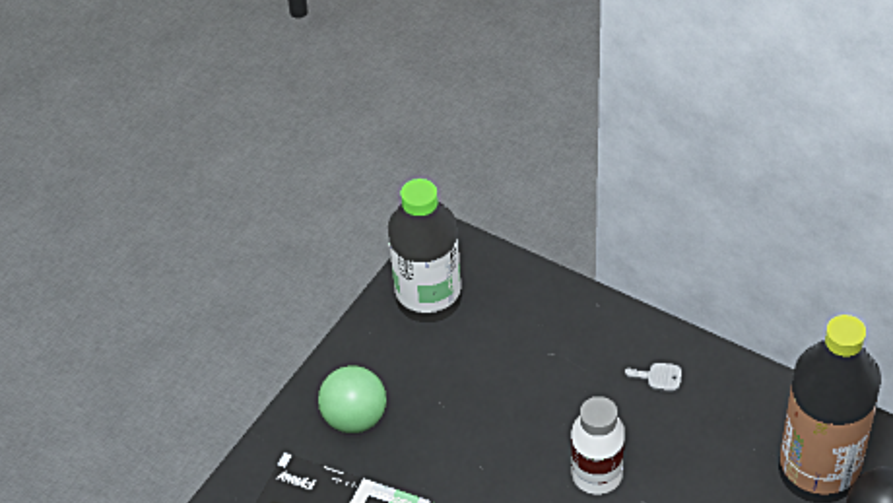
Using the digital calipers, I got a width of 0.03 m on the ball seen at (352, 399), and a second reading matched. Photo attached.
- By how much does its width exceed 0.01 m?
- 0.02 m
